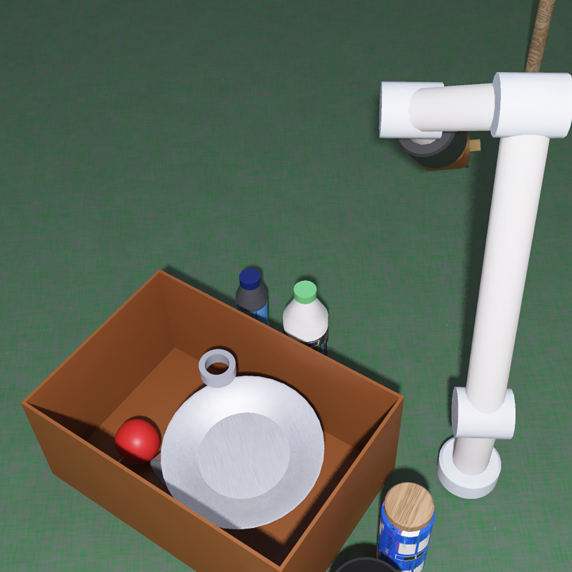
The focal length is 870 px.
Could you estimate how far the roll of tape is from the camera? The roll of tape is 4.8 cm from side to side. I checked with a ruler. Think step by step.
True span: about 4.8 cm (from the question)
Endpoints: (199, 368), (235, 368)
Span in the image = 235 - 199 = 36 px
Depth = focal length * true span / span in the image = 870 * 4.8 / 36 = 116.0 cm
